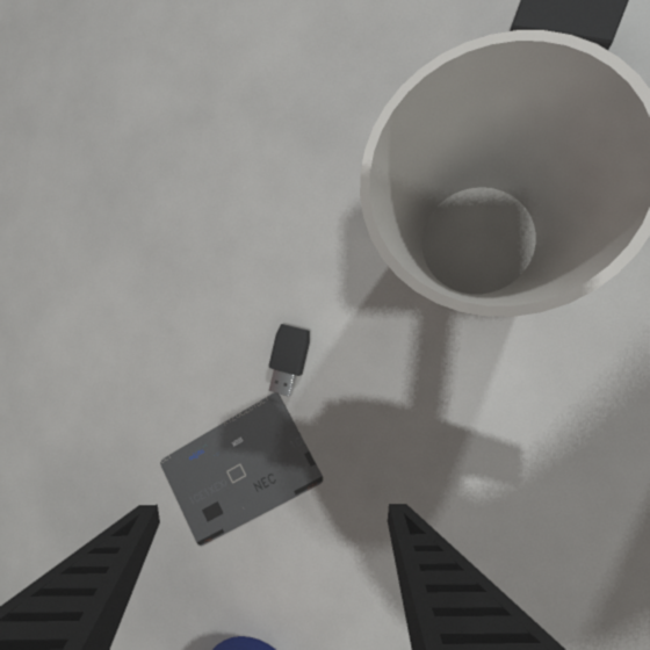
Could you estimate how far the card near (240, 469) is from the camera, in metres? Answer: 0.233 m
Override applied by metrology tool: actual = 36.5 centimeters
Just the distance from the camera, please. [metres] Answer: 0.365 m
